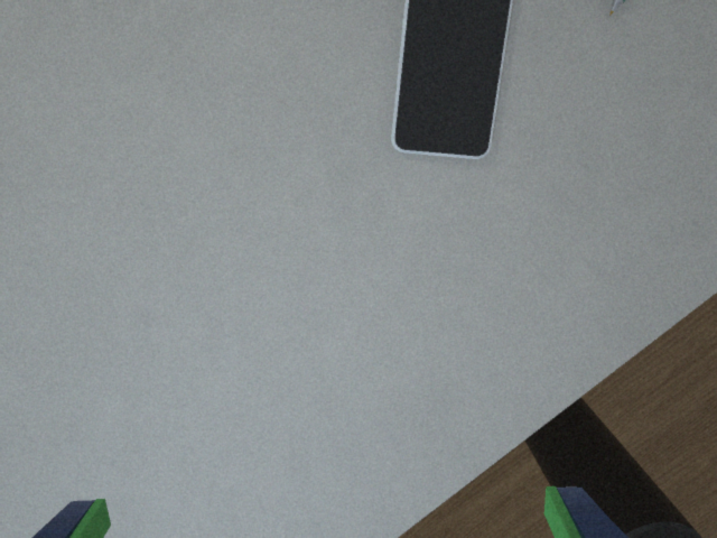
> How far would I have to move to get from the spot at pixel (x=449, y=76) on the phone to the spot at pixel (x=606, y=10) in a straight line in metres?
0.112
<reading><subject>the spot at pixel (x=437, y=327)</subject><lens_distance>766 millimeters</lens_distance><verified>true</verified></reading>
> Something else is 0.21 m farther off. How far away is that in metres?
0.976
